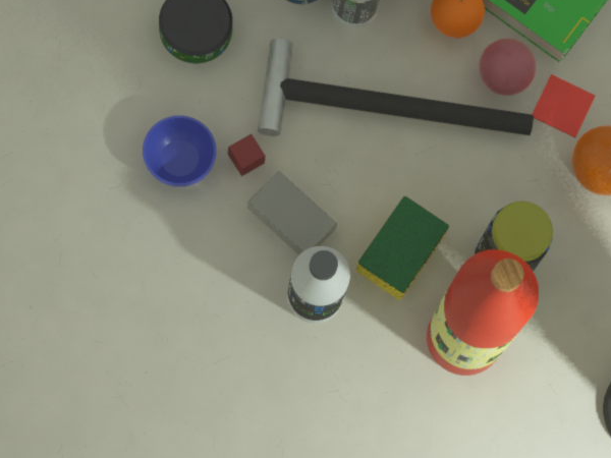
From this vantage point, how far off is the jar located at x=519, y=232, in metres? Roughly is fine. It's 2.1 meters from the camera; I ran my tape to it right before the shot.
2.1 meters
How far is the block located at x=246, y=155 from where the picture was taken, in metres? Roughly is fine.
2.2 meters
